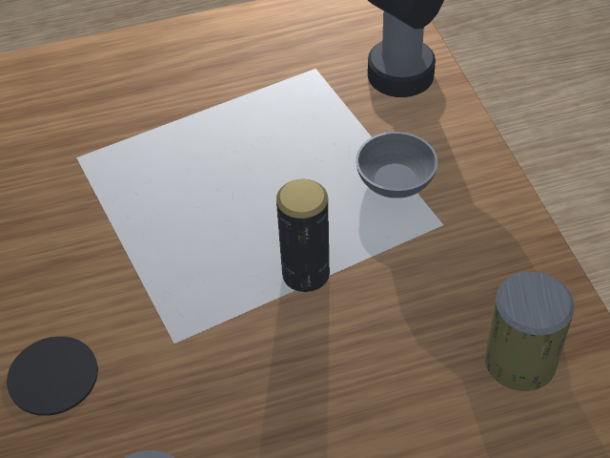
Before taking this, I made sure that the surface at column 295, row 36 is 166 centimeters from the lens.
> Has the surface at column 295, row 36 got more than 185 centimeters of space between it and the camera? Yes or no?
no
